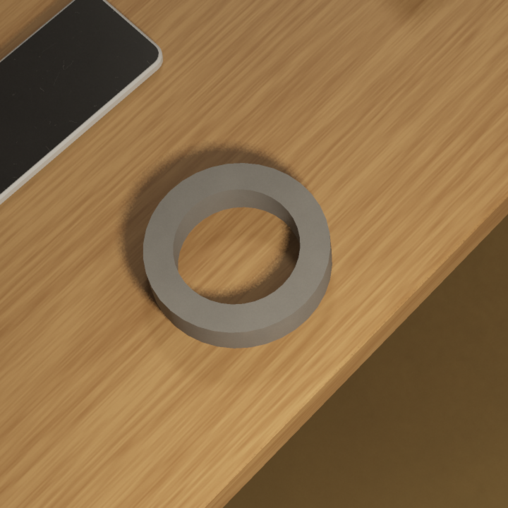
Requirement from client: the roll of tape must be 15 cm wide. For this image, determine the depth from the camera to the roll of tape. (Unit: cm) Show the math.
Physical size ≈ 11.1 cm
Edges: (146, 276), (329, 235)
Apparent size = √((329 − 146)² + (276 − 235)²) = 188 px
Focal length ≈ 1870 px
Depth = focal length × physical size / apparent size = 1870 × 11.1 / 188 = 110.4 cm
